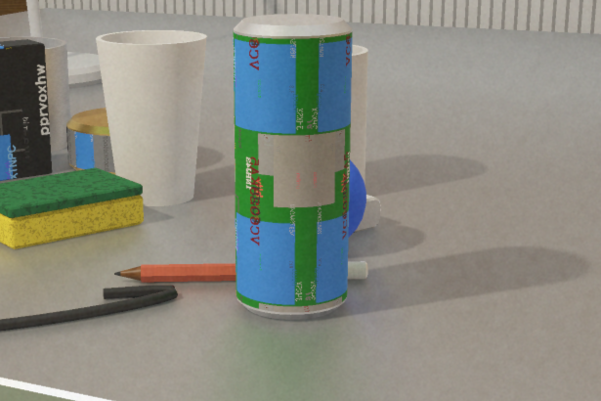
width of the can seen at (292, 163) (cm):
5.2
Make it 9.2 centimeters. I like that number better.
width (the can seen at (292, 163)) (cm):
5.2
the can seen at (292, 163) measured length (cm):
13.7
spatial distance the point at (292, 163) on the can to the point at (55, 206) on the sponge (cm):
19
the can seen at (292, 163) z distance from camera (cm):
53.2
